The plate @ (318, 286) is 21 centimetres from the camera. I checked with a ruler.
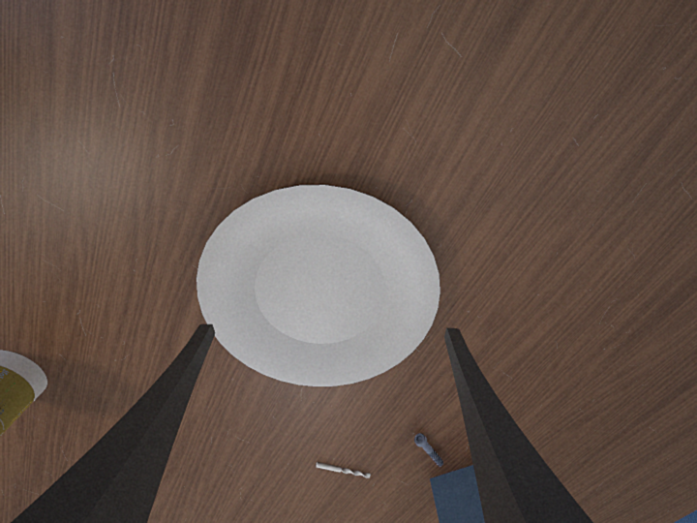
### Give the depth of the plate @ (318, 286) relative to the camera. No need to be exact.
21 centimetres

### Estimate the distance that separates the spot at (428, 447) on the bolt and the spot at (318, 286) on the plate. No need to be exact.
approximately 18 centimetres

